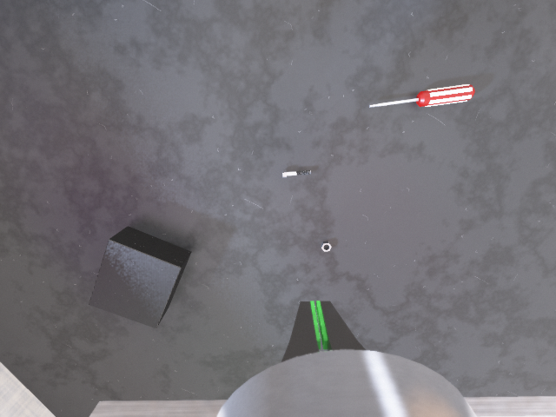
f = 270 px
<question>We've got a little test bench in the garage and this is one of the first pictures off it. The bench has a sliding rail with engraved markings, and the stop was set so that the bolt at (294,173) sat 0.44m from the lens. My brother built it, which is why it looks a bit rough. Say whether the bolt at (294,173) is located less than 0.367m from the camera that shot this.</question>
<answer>No</answer>
